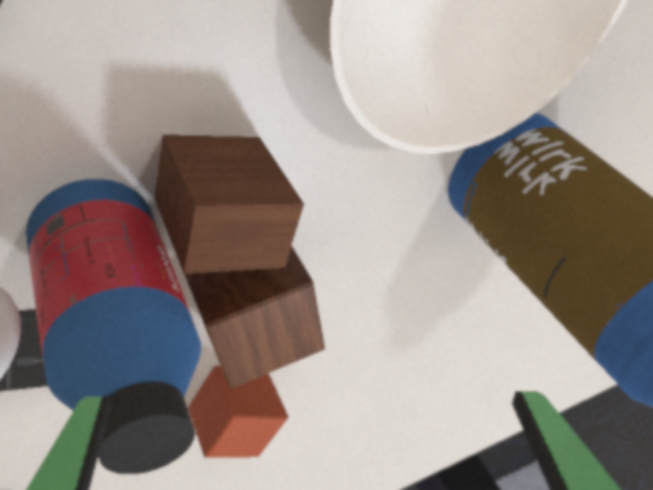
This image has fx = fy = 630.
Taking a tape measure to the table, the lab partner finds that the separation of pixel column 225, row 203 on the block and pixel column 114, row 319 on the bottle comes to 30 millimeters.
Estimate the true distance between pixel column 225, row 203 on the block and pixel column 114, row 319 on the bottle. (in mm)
30 millimeters
